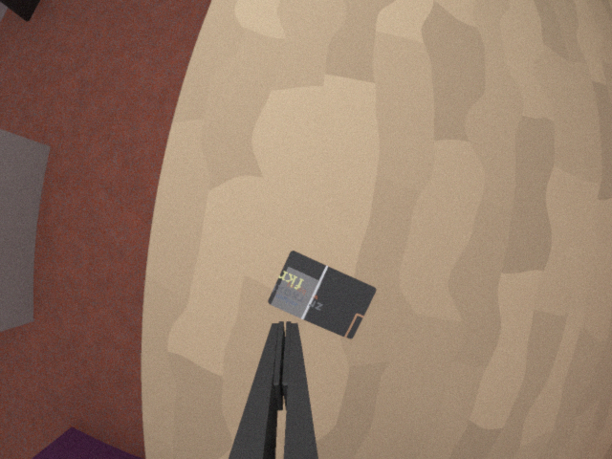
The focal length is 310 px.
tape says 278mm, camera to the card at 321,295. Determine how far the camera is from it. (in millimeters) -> 278
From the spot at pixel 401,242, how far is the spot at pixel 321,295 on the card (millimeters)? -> 87
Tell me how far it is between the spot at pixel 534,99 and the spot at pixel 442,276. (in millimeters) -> 242
